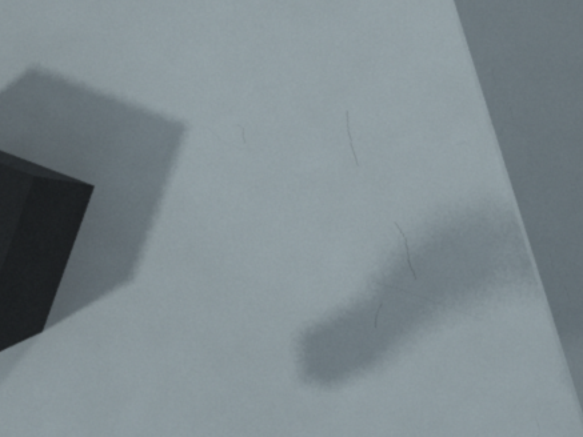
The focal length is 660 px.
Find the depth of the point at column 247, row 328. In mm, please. It's 205 mm away.
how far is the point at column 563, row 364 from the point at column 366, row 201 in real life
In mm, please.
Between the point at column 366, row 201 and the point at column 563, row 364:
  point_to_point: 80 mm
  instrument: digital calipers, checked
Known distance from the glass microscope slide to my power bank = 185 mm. Straight line: 80 mm.
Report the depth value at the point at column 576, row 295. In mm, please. The camera is 971 mm from the point at column 576, row 295.
